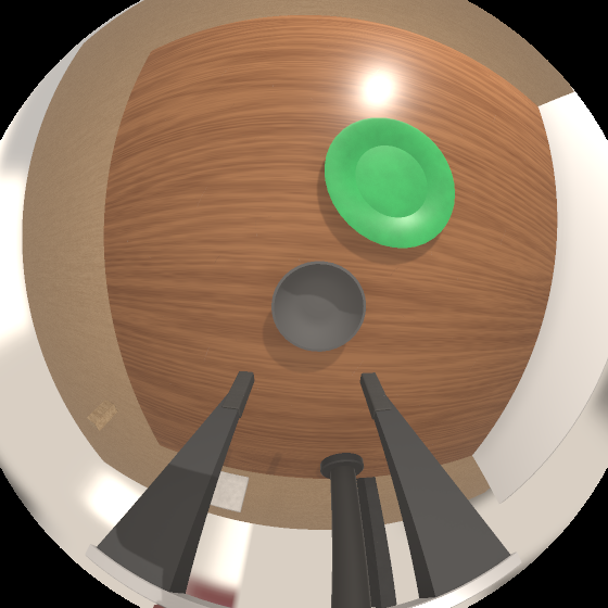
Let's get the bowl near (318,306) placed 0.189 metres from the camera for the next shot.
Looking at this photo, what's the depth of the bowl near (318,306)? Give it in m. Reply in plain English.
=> The depth of the bowl near (318,306) is 0.259 metres.
